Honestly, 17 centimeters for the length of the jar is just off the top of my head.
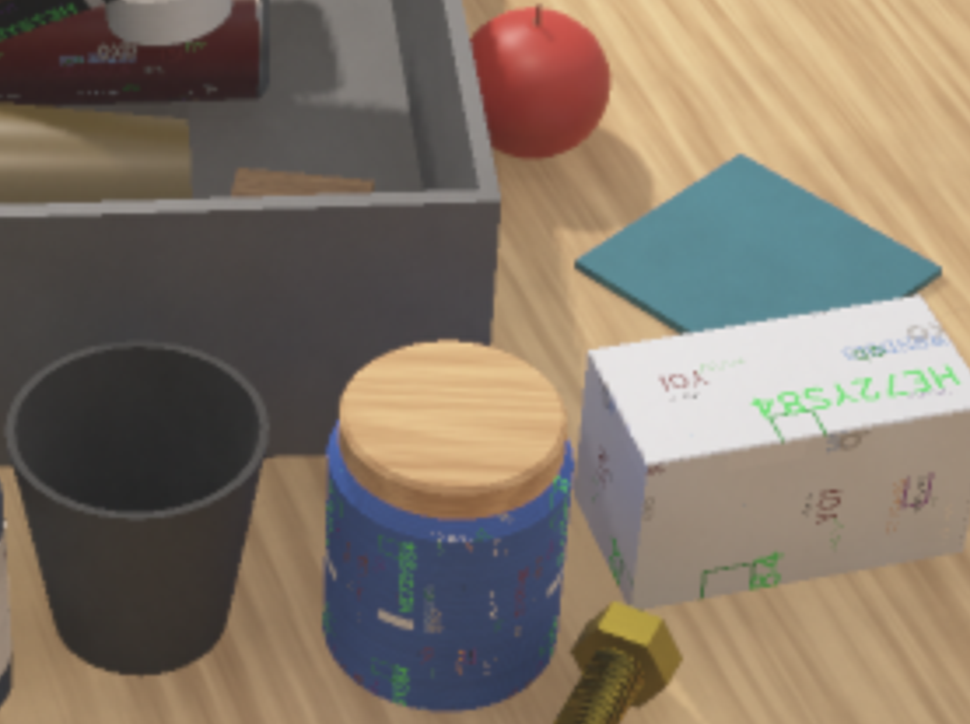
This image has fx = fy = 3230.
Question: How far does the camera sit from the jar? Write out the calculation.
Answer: Physical size ≈ 12.5 cm
Endpoints: (428, 706), (461, 344)
Apparent size = √((461 − 428)² + (706 − 344)²) = 364 px
Depth = focal length × physical size / apparent size = 3230 × 12.5 / 364 = 110.9 cm
